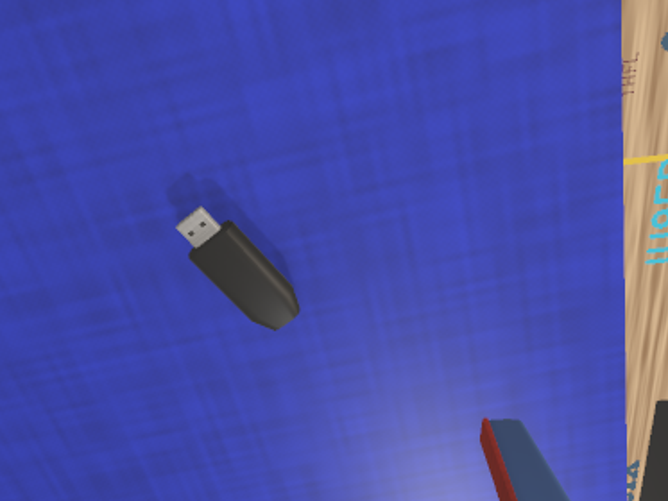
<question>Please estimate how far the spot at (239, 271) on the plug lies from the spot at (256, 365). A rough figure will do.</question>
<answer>3 cm</answer>
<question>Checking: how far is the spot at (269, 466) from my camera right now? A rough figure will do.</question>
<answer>18 cm</answer>
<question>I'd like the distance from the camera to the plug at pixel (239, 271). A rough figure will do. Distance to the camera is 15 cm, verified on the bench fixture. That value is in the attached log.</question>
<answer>15 cm</answer>
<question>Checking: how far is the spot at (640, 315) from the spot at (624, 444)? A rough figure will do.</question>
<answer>5 cm</answer>
